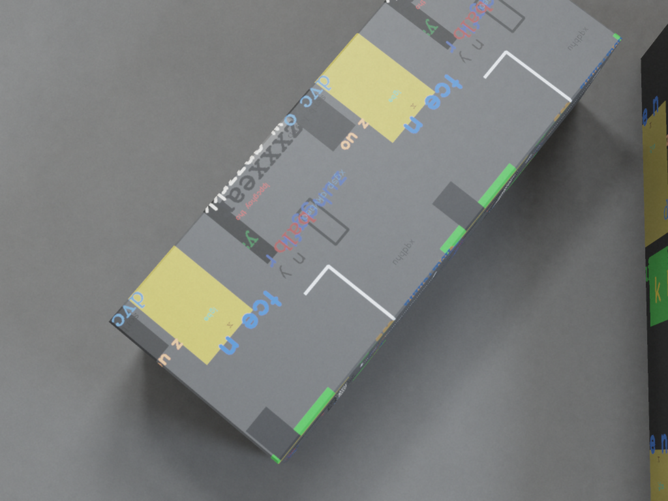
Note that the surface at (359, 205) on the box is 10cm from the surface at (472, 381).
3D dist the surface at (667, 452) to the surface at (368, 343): 12.7cm
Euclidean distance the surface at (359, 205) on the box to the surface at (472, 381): 10cm
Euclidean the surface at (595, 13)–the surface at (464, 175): 13.1cm
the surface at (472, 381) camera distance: 42.3cm
